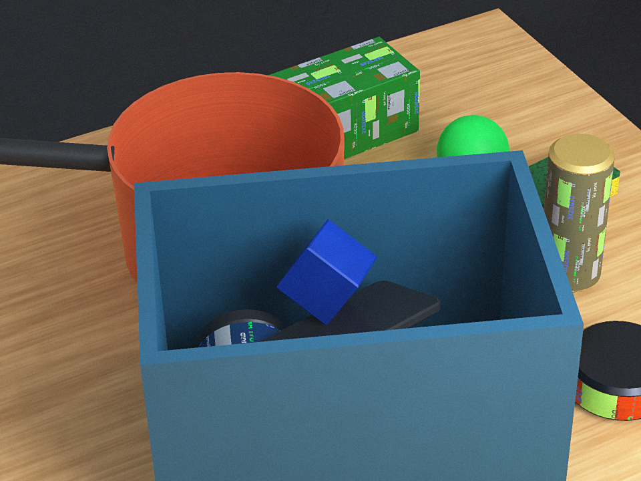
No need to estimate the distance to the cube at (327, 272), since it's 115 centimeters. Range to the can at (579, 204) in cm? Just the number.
126.2
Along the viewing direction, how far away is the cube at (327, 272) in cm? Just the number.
115
